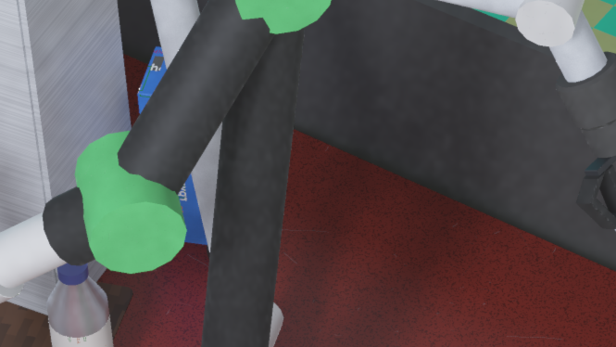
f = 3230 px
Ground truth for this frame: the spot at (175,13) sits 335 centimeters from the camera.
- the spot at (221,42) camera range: 303 centimeters
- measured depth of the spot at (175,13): 335 centimeters
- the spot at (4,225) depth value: 380 centimeters
